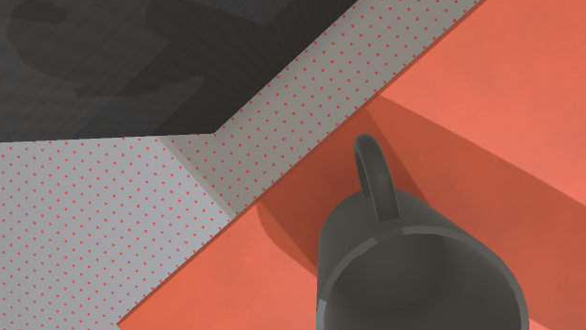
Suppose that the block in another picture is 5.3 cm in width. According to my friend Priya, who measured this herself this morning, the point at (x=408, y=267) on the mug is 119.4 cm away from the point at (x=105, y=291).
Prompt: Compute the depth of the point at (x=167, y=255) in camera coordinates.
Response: 123.8 cm

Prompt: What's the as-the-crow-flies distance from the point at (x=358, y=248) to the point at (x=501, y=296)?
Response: 8 cm

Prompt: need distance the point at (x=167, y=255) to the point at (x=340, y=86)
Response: 70.4 cm

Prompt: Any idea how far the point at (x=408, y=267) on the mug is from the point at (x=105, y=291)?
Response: 119.4 cm

